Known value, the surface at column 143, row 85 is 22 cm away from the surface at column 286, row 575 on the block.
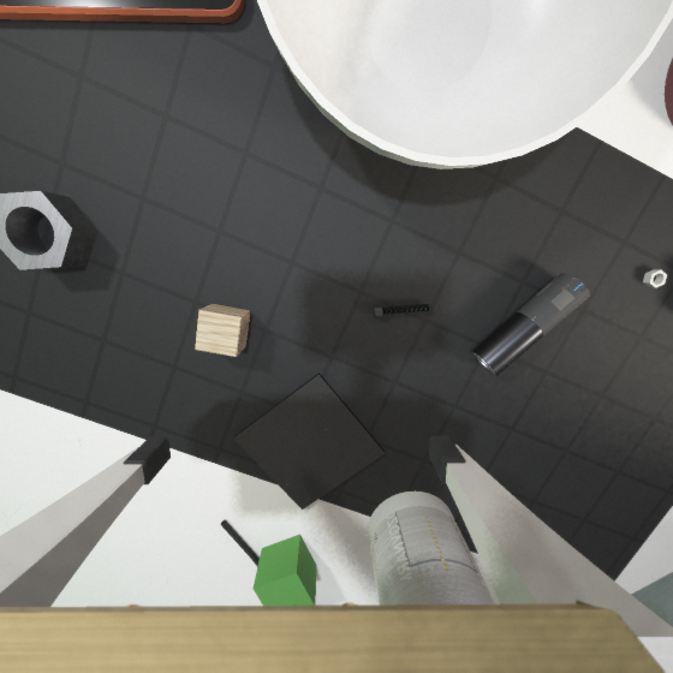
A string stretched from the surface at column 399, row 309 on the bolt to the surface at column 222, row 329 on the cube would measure 8 cm.
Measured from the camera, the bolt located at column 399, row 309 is 15 cm away.
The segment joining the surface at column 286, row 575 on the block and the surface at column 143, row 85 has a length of 22 cm.
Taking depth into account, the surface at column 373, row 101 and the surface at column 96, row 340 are 16 cm apart.
